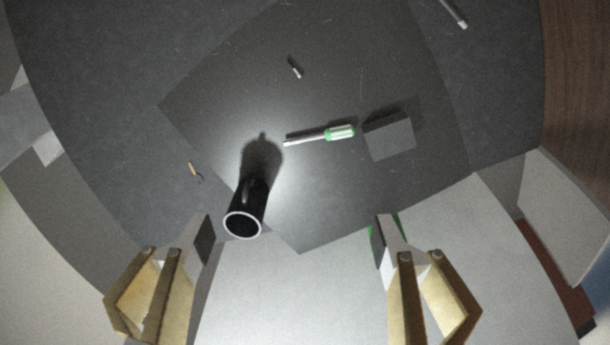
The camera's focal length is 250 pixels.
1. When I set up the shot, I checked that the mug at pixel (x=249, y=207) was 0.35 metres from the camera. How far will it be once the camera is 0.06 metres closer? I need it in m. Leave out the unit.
0.29
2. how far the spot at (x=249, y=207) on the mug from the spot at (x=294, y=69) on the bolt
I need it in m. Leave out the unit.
0.2
